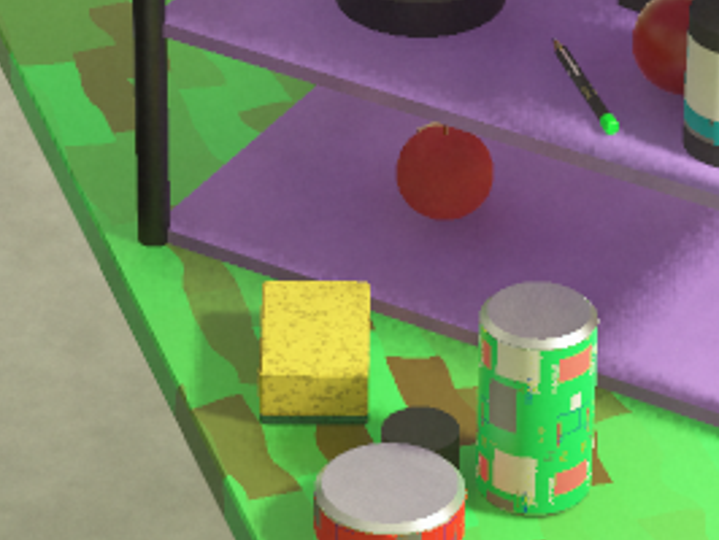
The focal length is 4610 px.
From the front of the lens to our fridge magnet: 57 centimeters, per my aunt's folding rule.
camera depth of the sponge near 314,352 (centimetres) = 269
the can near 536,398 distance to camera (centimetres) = 257
